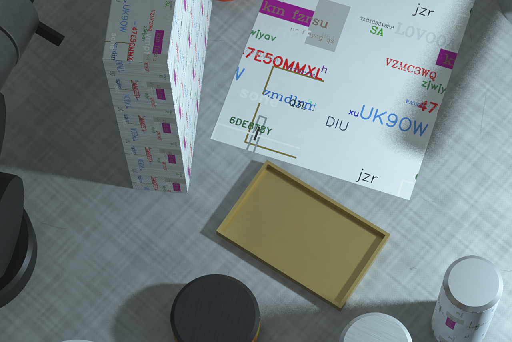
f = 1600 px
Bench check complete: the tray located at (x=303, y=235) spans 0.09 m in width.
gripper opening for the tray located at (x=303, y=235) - 0.09 m
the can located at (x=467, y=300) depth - 1.36 m
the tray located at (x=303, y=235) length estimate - 0.14 m
